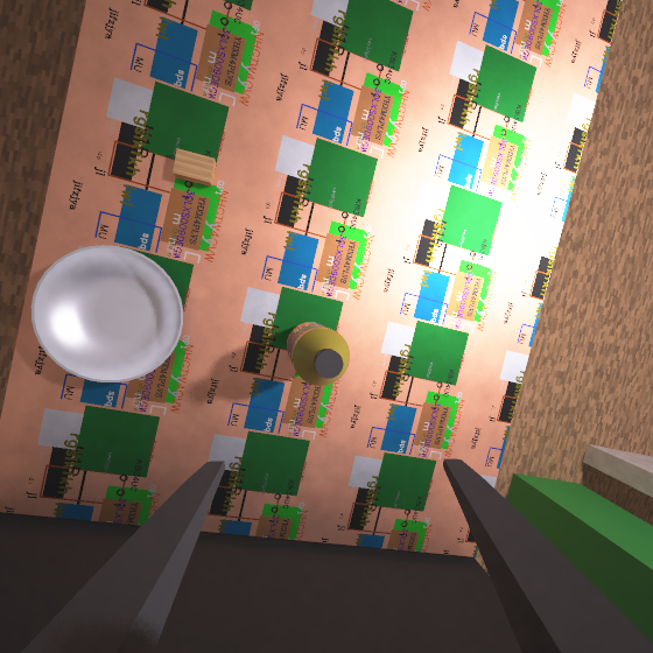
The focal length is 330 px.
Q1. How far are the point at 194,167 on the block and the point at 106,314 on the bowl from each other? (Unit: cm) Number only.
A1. 22.3

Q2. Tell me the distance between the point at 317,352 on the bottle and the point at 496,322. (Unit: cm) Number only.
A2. 34.9

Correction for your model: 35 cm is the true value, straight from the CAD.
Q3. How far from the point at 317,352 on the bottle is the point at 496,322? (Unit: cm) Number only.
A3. 35

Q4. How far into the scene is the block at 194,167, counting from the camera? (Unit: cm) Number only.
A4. 42.7

